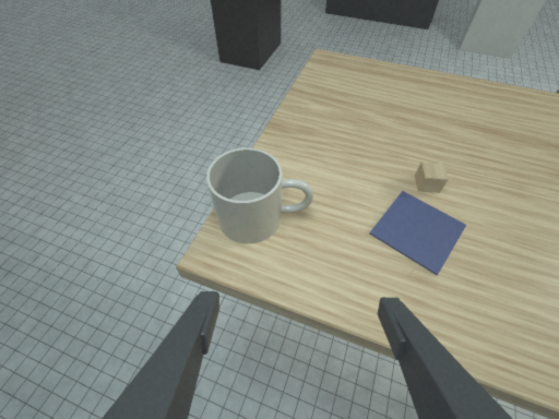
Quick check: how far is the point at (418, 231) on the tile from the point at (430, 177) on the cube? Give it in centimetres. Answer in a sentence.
Measured in 3D, the distance from the point at (418, 231) on the tile to the point at (430, 177) on the cube is 7.5 centimeters.
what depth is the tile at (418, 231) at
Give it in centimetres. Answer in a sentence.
Along the camera's viewing axis, the tile at (418, 231) is 38.4 centimeters out.
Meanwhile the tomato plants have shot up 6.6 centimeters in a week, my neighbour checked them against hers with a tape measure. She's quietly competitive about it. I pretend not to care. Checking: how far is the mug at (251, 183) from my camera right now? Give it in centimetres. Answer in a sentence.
The range from the camera to the mug at (251, 183) is 40.8 centimeters.
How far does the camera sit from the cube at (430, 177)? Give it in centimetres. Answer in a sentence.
The distance between the lens and the cube at (430, 177) is 40.4 centimeters.
